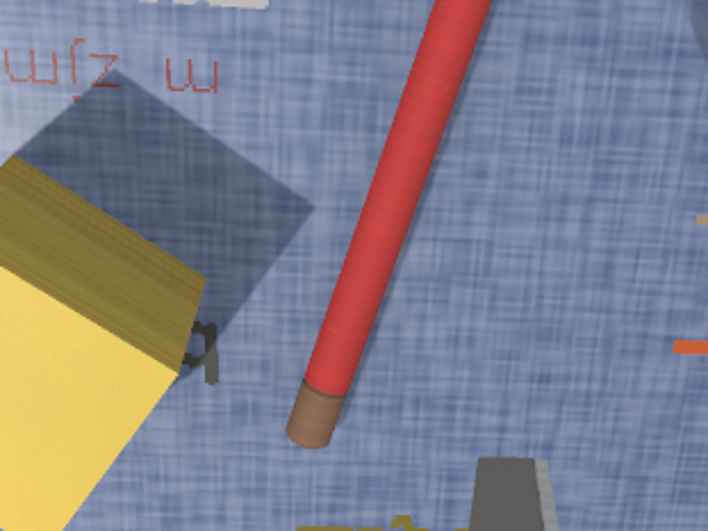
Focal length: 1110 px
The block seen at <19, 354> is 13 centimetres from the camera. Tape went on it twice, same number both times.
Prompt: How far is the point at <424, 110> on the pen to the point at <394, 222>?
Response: 1.6 centimetres

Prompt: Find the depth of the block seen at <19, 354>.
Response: That's 13 centimetres.

